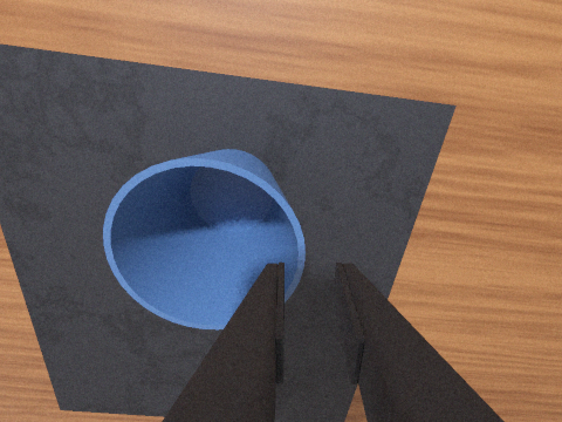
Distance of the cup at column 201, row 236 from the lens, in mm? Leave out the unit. 184
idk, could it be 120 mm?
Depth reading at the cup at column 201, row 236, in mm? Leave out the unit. 184
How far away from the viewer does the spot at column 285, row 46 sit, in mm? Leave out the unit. 157
